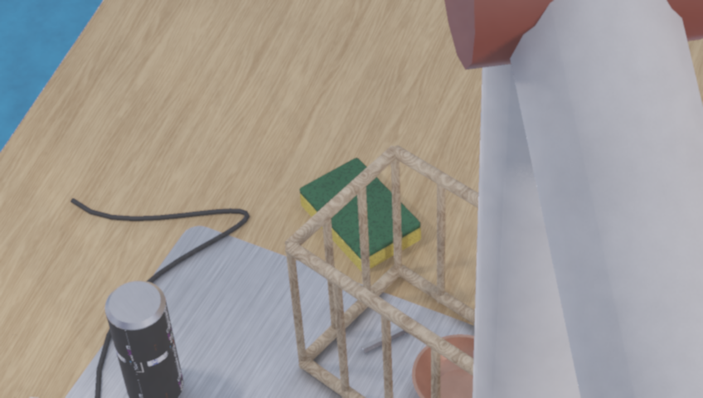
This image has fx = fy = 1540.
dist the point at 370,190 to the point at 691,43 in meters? 0.423 meters
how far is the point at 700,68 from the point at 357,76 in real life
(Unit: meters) 0.375 meters
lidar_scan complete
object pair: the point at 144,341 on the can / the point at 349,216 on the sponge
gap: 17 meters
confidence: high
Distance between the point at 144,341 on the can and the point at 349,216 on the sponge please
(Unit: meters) It looks closer to 0.283 meters, so I'd double-check that 17 meters.
